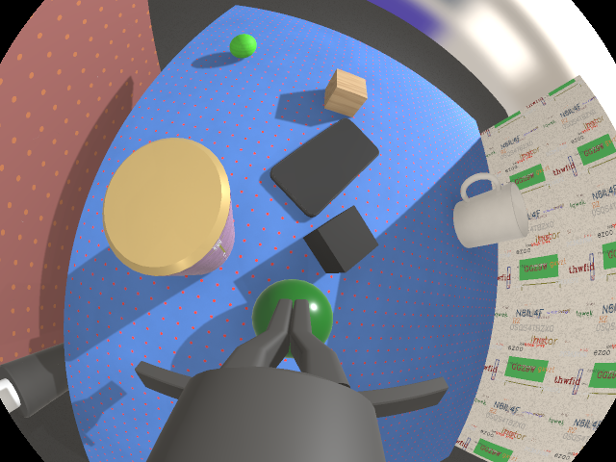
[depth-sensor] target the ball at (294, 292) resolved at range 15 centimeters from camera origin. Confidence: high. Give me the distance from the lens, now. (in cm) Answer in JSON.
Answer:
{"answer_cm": 15}
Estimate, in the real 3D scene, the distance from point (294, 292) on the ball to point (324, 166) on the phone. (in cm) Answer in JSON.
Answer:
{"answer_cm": 14.3}
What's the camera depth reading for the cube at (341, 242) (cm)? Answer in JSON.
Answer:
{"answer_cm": 18.1}
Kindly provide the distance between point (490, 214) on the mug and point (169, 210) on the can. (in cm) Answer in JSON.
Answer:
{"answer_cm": 35.3}
